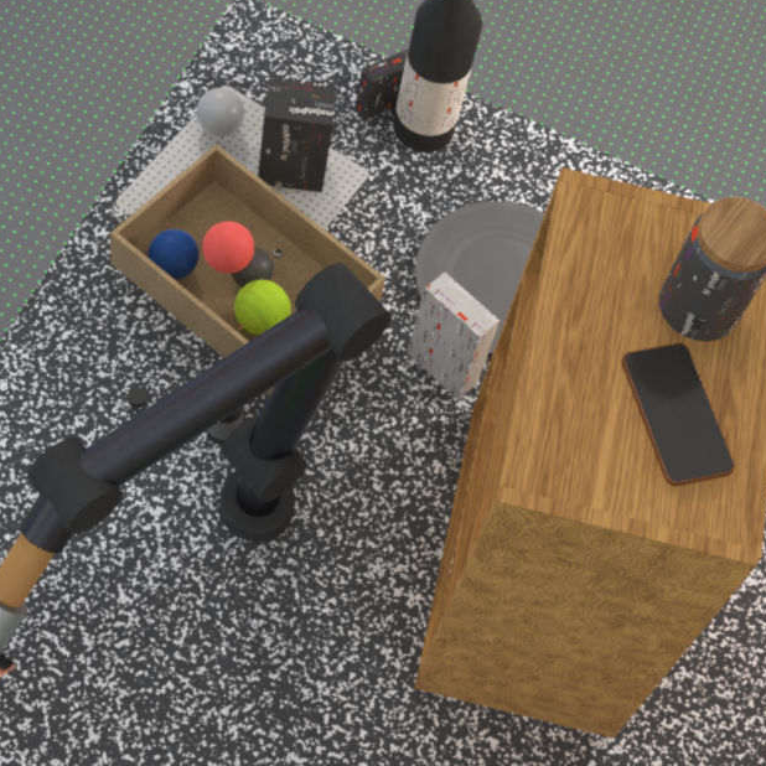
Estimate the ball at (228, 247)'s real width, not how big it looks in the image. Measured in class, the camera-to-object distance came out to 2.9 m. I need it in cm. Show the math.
Distance: about 290.0 cm (your figure)
Opposite edges: (202, 247), (253, 247)
Span in pixels = 253 - 202 = 51 px
Focal length: about 1720 px
Actual span = distance * span in pixels / focal length = 290.0 * 51 / 1720 = 8.6 cm
